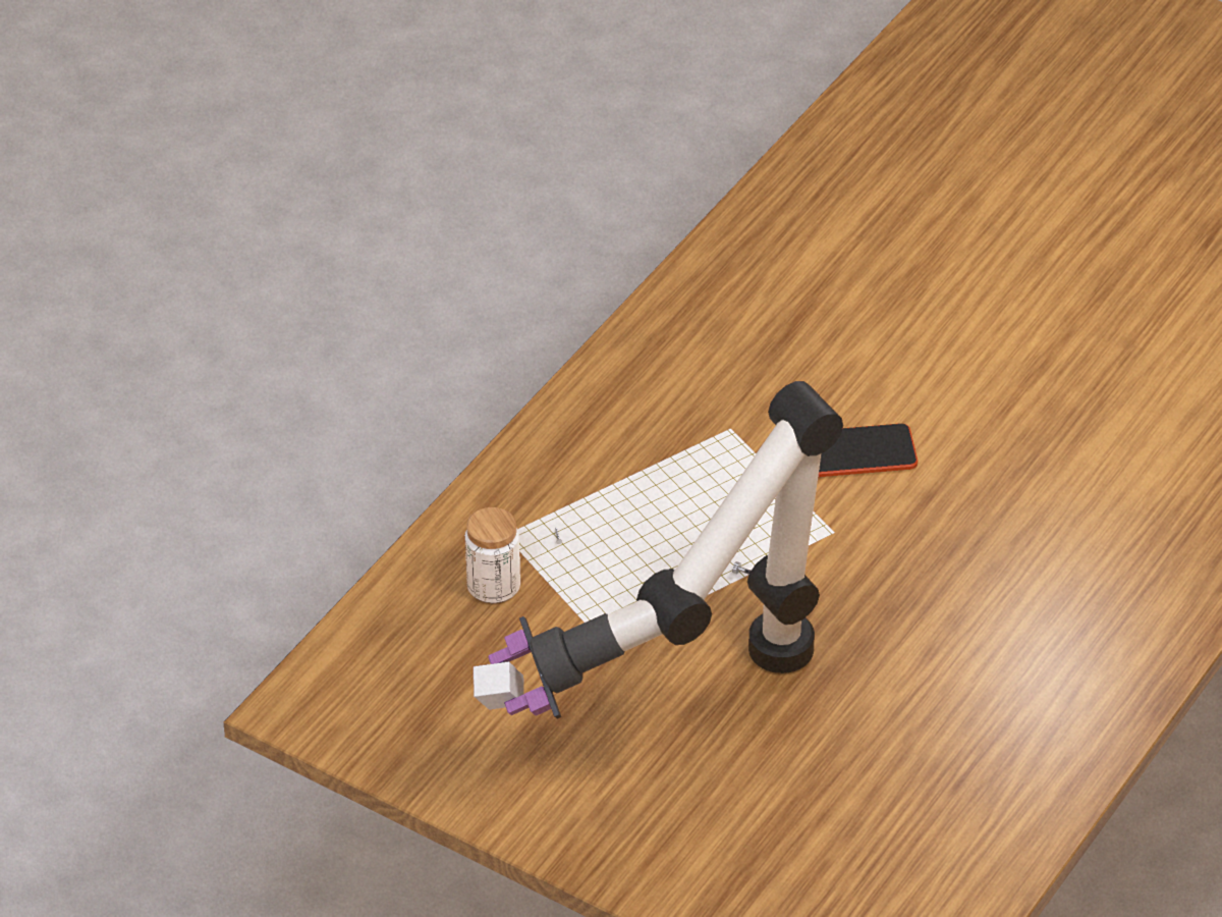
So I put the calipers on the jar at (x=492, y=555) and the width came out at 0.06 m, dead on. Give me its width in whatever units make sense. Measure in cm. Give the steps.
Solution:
True size ~ 6.0 cm, as given
Answer: 6.0 cm
